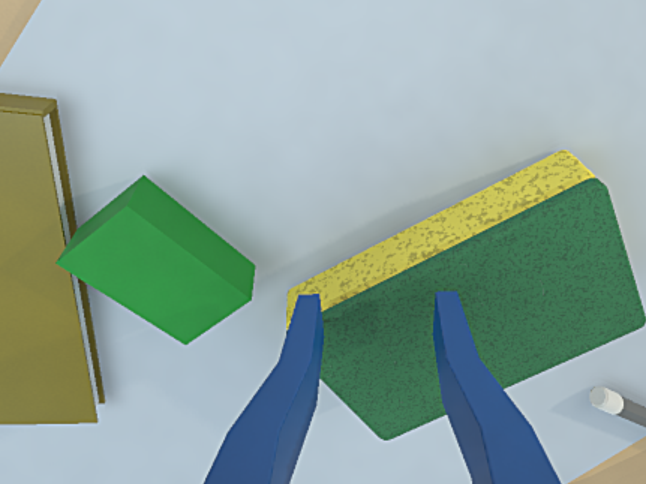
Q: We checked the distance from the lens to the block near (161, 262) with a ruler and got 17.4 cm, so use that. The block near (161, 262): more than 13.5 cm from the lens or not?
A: Yes.
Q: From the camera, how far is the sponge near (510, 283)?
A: The depth is 17.6 cm.
